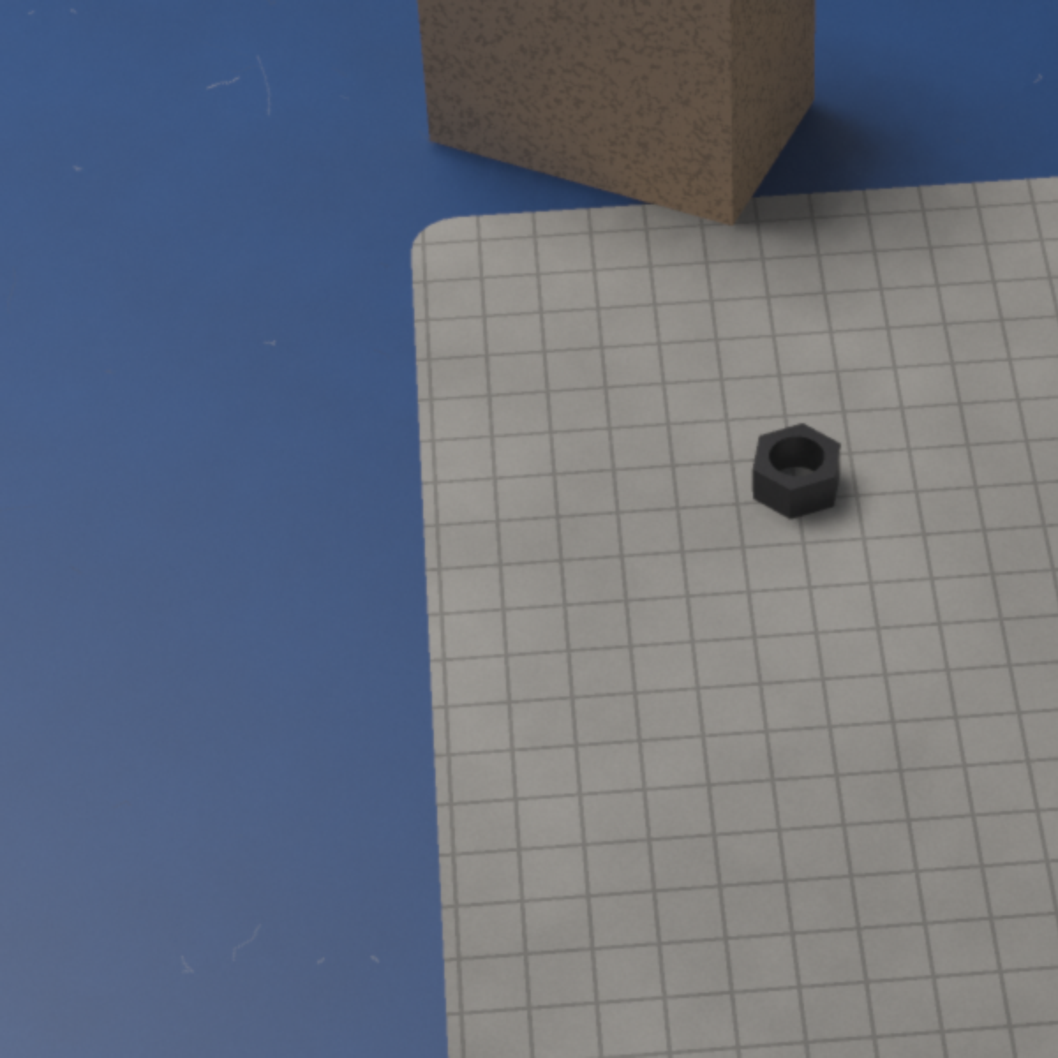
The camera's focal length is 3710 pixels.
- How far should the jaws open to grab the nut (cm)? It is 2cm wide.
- 2cm
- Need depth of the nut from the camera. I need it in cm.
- The camera is 87cm from the nut.
